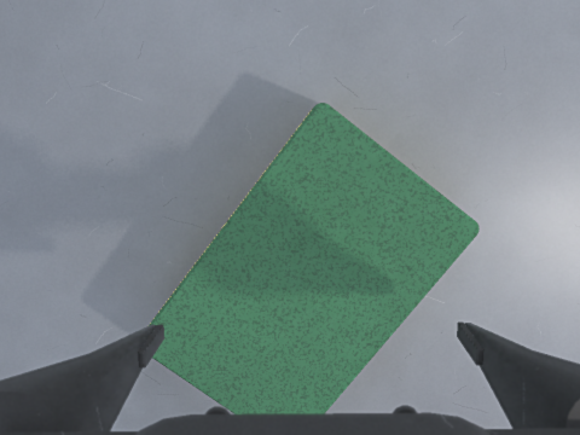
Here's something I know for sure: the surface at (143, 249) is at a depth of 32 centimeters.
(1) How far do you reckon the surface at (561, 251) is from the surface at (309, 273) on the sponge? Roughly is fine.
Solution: 16 centimeters
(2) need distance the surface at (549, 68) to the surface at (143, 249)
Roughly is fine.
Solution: 26 centimeters
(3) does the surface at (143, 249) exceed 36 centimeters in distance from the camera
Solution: No
